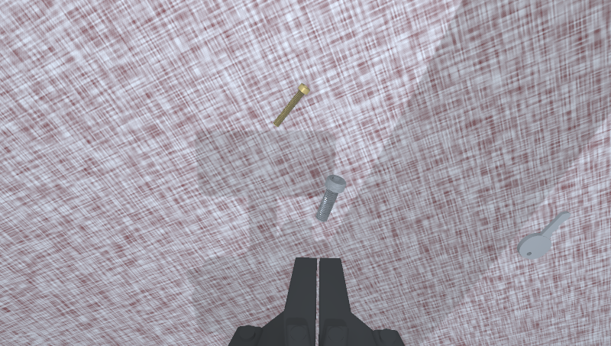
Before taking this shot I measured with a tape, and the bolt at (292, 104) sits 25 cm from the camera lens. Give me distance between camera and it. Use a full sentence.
The camera sees the bolt at (292, 104) at a depth of 25 cm.
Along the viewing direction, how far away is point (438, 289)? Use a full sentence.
Point (438, 289) sits 35 cm from the camera.
